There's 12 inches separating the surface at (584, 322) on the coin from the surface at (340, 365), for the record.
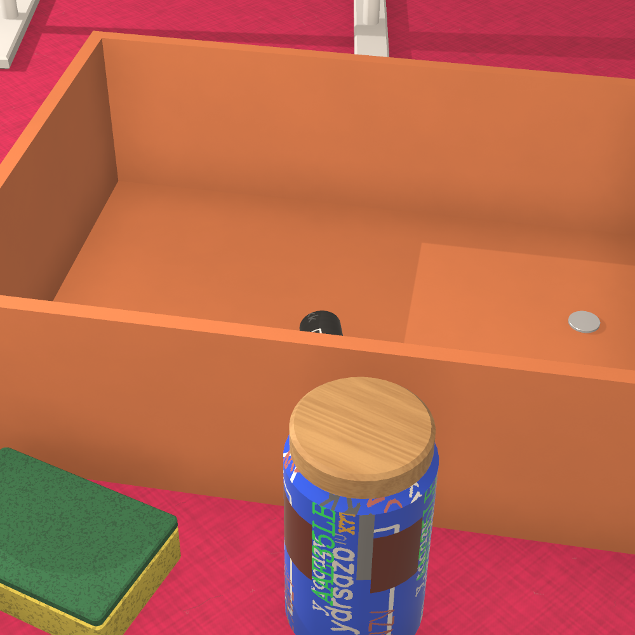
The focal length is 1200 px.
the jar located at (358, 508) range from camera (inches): 24.4
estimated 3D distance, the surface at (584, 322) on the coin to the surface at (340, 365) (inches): 12
